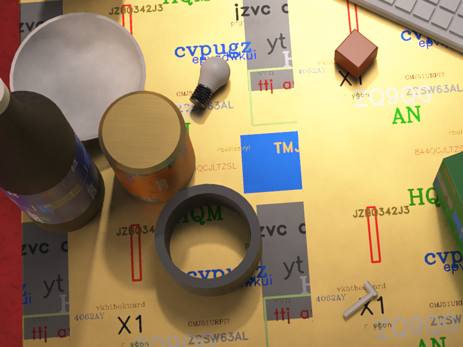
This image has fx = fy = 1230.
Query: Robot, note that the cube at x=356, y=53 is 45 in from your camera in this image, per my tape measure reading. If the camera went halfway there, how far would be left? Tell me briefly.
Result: It works out to 22.5 in.
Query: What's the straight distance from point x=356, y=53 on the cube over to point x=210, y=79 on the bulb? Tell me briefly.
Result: The distance from point x=356, y=53 on the cube to point x=210, y=79 on the bulb is 5.4 in.
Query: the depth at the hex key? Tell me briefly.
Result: In camera coordinates, the hex key has a depth of 43.3 in.
